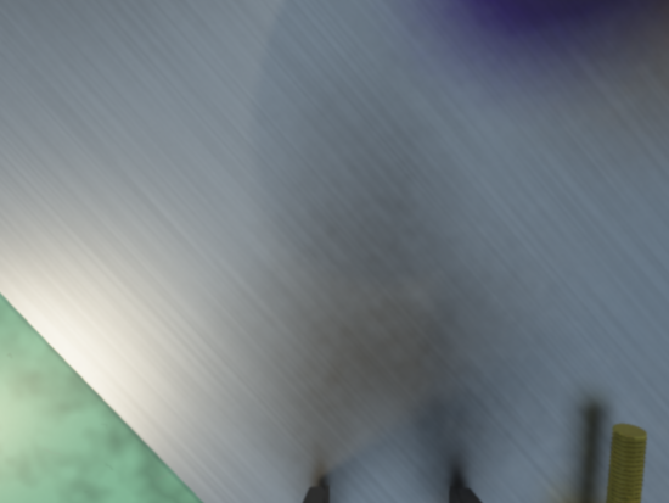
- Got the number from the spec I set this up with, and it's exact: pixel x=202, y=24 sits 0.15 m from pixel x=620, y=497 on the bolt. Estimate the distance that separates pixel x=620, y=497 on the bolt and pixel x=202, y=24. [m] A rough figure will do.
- The direct distance between pixel x=620, y=497 on the bolt and pixel x=202, y=24 works out to 0.15 m.
